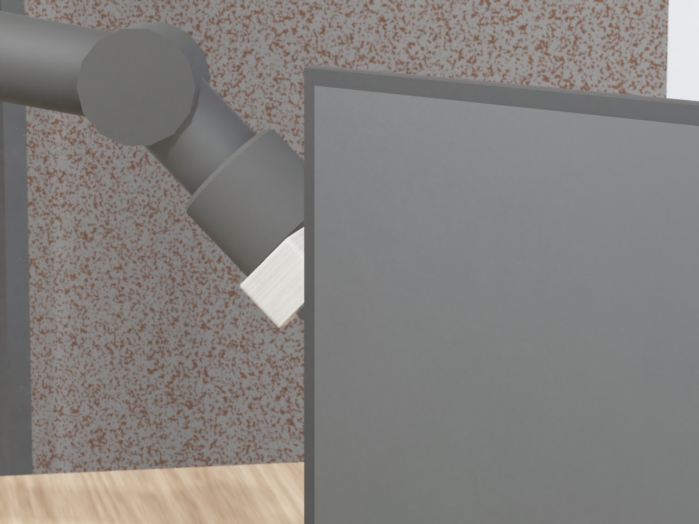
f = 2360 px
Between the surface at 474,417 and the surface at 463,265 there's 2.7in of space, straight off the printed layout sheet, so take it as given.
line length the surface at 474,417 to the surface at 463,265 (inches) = 2.7
